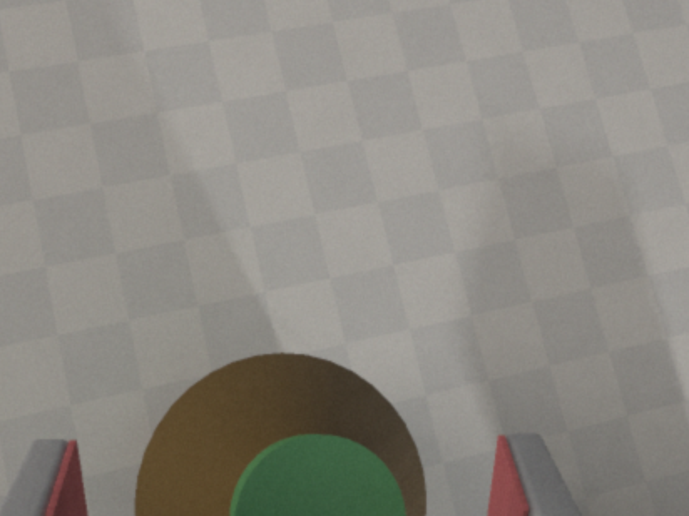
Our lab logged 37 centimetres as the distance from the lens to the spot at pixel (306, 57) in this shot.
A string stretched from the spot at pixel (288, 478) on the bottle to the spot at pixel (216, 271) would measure 19 centimetres.
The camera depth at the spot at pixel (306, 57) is 37 centimetres.
